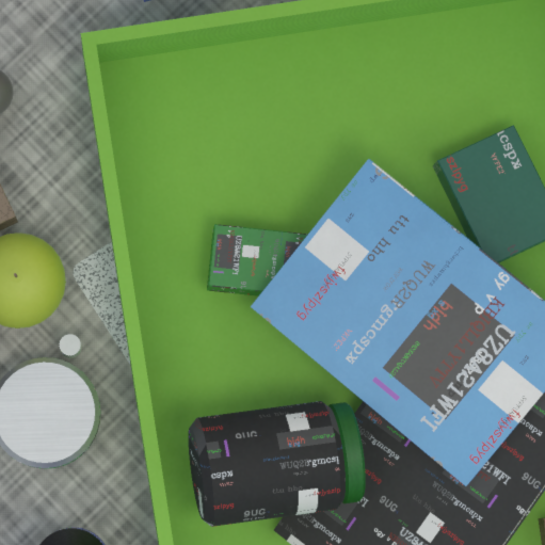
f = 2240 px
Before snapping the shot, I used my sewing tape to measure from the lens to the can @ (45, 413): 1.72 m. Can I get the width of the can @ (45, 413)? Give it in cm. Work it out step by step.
Distance from the camera ≈ 172.0 cm (given)
Edges: (6, 452), (84, 374)
Apparent span = √((84 − 6)² + (452 − 374)²) = 110 px
Physical span = distance from the camera × apparent span ÷ focal length = 172.0 × 110 ÷ 2240 = 8.4 cm
